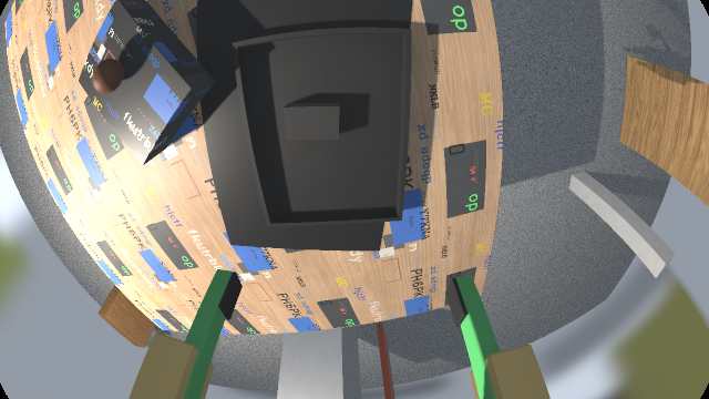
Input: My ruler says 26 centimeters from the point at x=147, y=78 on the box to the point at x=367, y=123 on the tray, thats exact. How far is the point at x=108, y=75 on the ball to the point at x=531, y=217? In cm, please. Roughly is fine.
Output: 209 centimeters
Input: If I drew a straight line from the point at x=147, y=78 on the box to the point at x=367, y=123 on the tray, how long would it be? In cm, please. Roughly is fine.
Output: Based on your figure, 26 centimeters.
